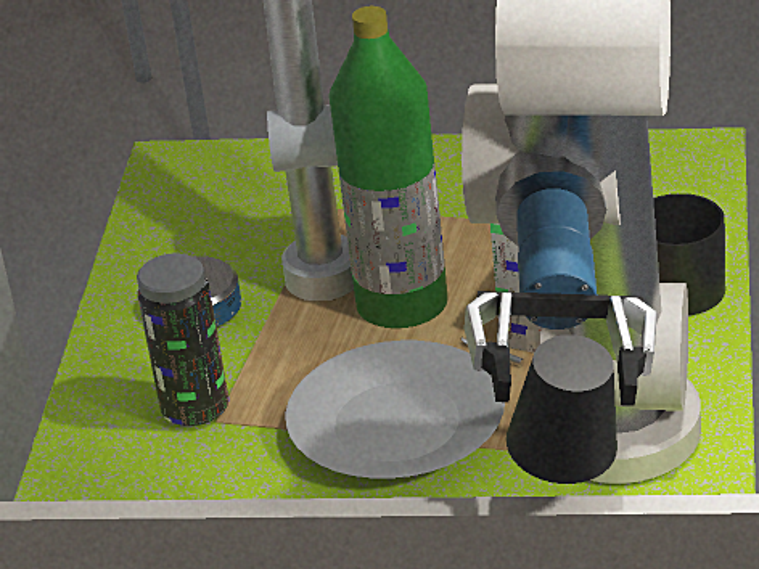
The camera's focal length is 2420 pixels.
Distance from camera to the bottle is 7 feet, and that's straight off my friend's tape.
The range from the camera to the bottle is 7 feet.
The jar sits 7 feet from the camera.
